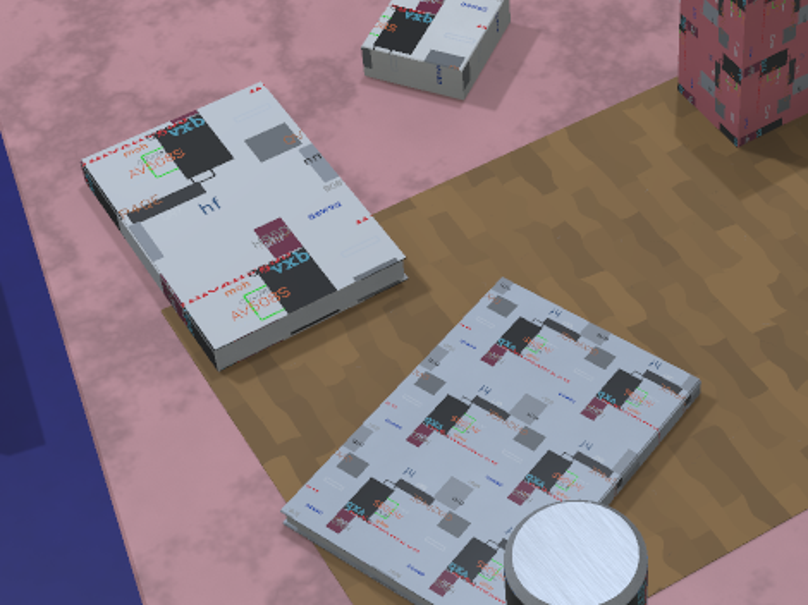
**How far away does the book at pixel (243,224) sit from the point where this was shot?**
around 123cm

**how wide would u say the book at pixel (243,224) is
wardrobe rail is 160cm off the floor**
around 13cm

